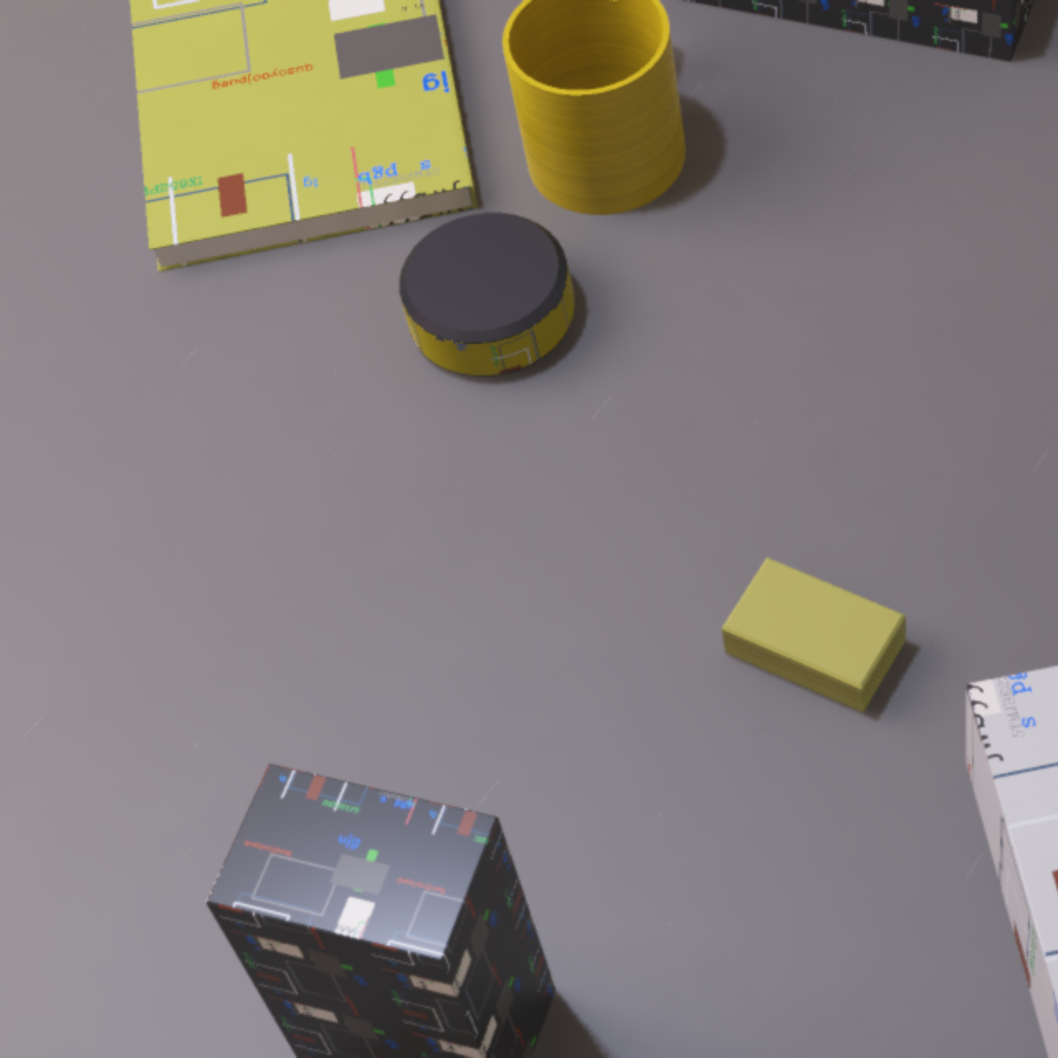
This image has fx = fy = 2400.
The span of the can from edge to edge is 84 mm.
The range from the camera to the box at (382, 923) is 862 mm.
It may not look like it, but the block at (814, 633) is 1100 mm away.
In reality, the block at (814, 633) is 48 mm wide.
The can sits 1213 mm from the camera.
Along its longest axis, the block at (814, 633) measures 76 mm.
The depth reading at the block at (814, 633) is 1100 mm.
